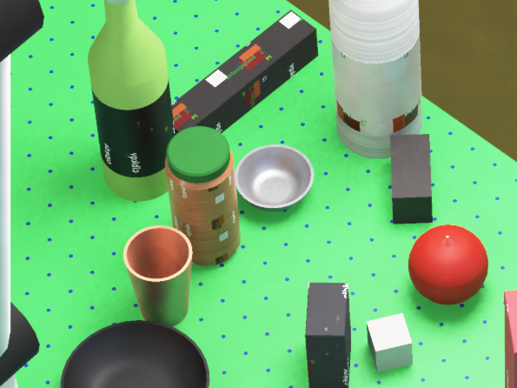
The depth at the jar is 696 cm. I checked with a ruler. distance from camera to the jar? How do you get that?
Distance from the camera ≈ 696.0 cm (given)
There's nothing to calculate: the depth is 696.0 cm.
